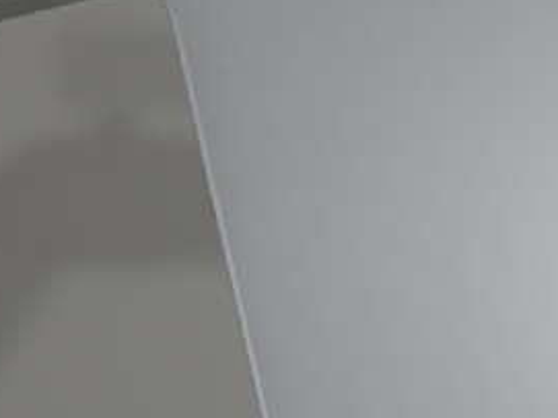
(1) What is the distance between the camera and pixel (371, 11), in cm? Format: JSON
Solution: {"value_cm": 19.6}
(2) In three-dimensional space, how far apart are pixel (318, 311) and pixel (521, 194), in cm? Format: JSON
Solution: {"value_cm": 5.7}
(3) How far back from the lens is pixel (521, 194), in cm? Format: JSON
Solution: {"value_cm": 21}
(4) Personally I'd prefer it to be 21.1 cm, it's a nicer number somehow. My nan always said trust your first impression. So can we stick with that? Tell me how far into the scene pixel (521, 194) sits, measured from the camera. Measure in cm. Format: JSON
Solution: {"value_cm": 21}
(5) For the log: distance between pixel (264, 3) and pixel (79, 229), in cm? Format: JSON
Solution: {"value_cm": 6.8}
